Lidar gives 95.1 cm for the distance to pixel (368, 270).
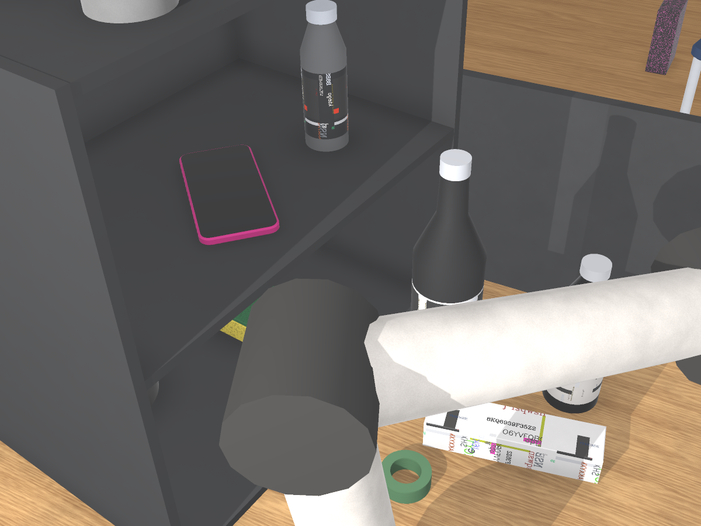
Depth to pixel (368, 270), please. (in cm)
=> 95.1 centimetres
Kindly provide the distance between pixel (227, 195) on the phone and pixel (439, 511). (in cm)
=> 31.9 centimetres
